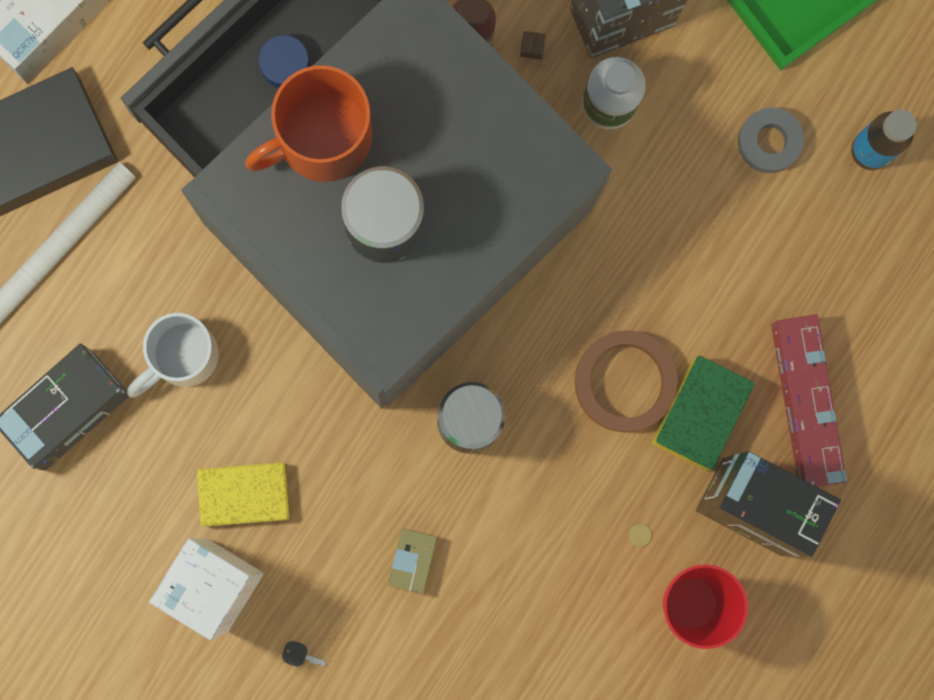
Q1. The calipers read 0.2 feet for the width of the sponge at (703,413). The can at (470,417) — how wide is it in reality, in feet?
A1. ~0.2 feet

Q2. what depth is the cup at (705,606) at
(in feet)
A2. ~6.6 feet

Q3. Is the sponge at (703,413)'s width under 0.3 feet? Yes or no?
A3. Yes

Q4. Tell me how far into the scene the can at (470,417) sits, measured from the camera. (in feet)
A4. ~6.3 feet

